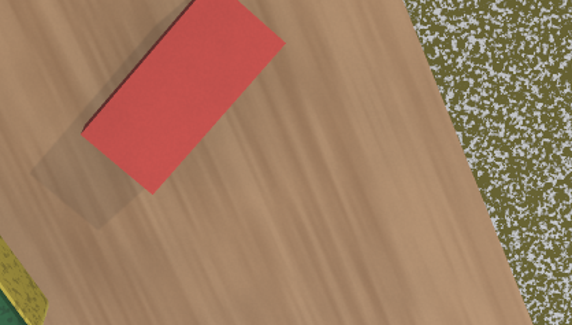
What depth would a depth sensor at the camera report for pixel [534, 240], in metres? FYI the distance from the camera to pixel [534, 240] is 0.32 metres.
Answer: 0.32 metres
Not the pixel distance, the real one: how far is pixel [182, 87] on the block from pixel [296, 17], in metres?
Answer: 0.044 metres
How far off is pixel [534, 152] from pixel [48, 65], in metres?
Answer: 0.154 metres
